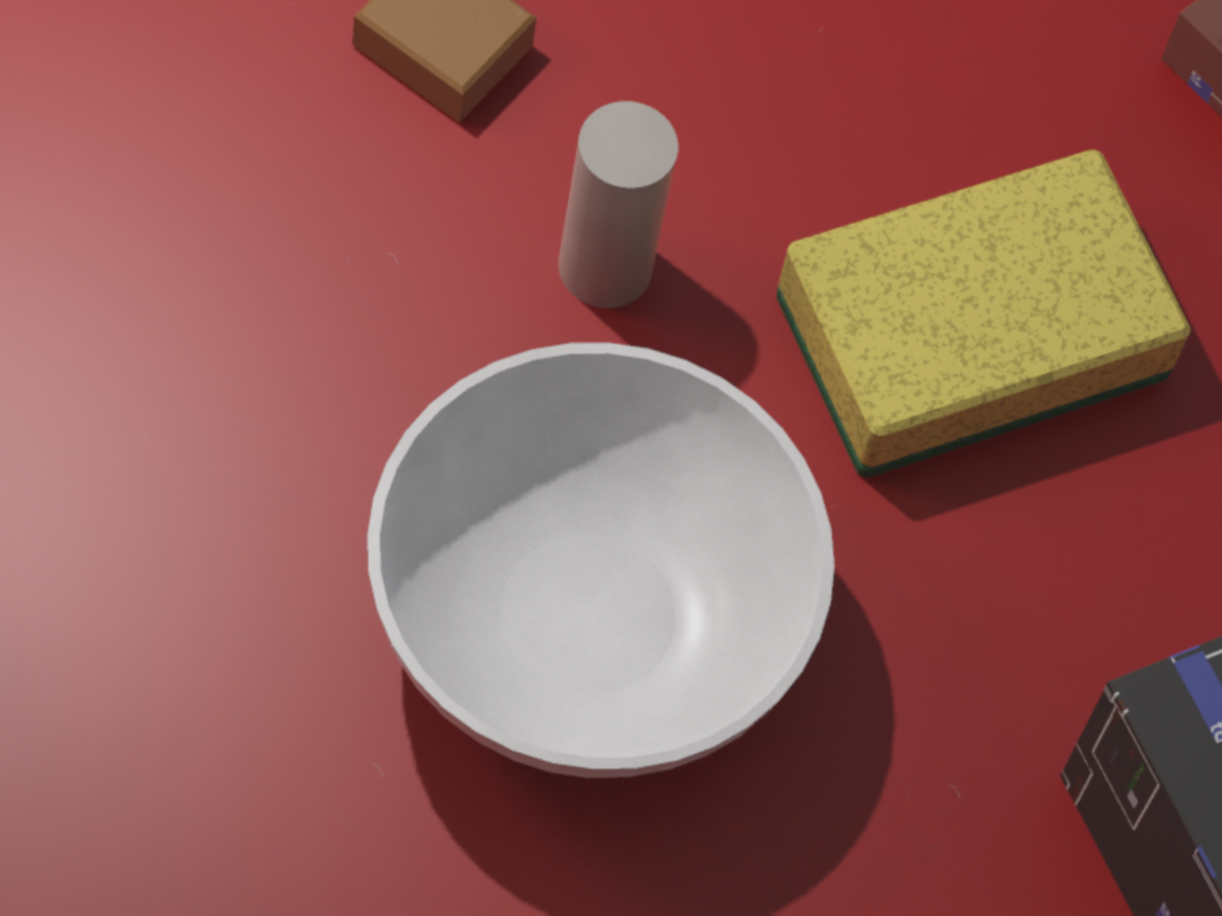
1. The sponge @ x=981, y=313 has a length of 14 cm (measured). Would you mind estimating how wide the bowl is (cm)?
16.8 cm
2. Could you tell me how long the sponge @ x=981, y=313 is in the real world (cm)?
14 cm
